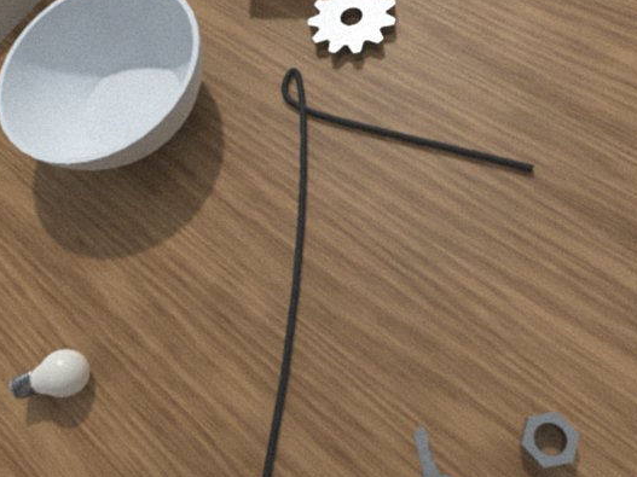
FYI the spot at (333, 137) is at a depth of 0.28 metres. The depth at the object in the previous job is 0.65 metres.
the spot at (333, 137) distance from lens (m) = 0.28
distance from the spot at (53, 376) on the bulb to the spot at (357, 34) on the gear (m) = 0.22
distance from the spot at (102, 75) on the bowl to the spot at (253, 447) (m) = 0.22
